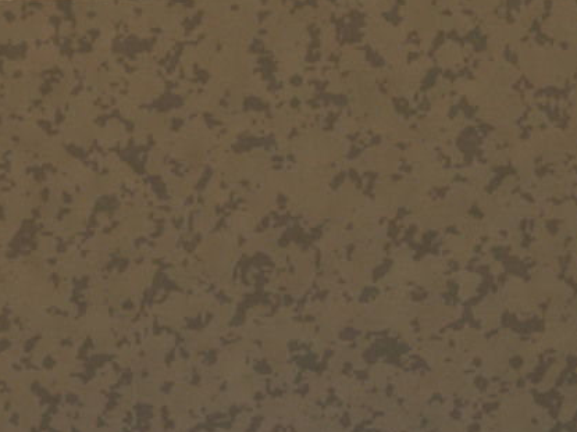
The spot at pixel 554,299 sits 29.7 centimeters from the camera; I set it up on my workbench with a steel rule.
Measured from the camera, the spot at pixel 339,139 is 28.4 centimeters away.
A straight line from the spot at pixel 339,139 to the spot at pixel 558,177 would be 3.5 centimeters long.
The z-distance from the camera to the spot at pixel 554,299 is 29.7 centimeters.
